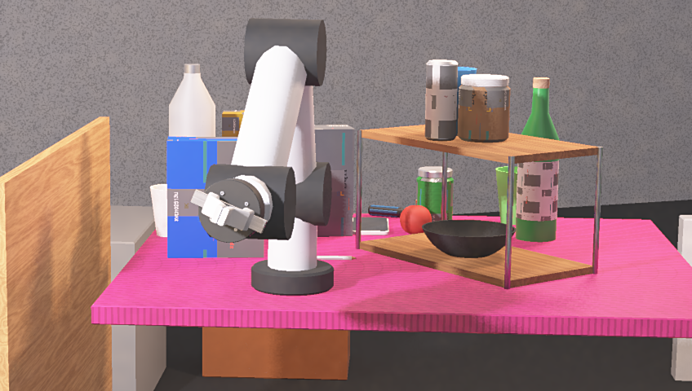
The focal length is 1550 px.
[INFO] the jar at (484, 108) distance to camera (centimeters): 259
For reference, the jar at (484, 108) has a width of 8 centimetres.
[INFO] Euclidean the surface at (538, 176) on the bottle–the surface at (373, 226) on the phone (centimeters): 31
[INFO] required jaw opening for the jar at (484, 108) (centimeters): 8
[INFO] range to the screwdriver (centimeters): 291
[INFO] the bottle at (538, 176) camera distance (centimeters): 268
